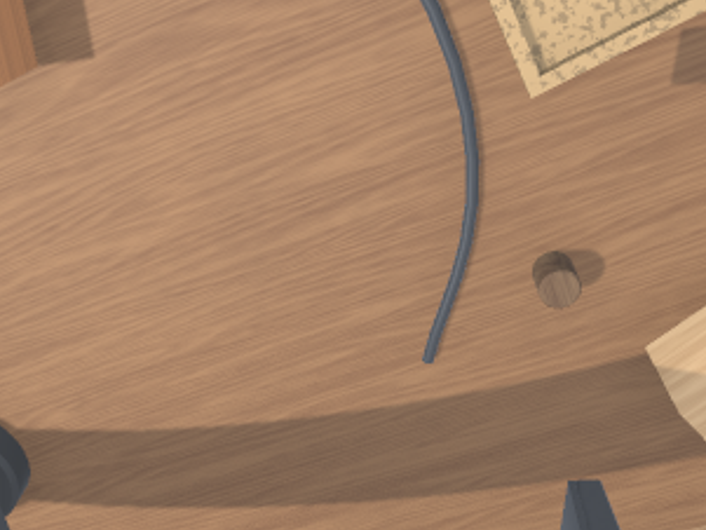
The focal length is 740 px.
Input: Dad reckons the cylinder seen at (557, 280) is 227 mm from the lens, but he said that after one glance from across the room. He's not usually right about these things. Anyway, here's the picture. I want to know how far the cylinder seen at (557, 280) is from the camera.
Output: Approx. 374 mm.
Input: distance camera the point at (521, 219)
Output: Approx. 386 mm.
